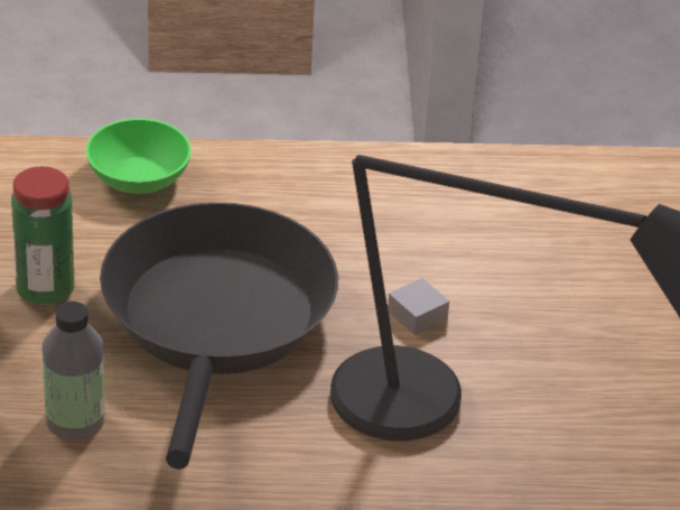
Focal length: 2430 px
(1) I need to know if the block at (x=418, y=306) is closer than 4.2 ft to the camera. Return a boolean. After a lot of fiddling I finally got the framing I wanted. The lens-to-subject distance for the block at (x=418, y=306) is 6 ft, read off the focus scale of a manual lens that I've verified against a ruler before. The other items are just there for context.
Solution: false
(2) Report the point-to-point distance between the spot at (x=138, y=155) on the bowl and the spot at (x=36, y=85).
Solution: 3.7 ft
